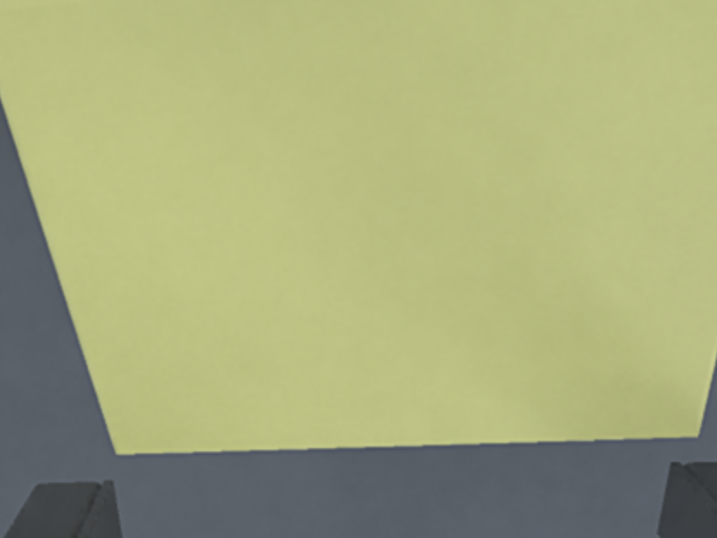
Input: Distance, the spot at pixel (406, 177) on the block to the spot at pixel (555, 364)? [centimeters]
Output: roughly 3 cm
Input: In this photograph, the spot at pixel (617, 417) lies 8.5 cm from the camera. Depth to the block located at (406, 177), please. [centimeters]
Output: roughly 7.2 cm
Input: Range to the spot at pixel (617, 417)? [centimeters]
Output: 8.5 cm
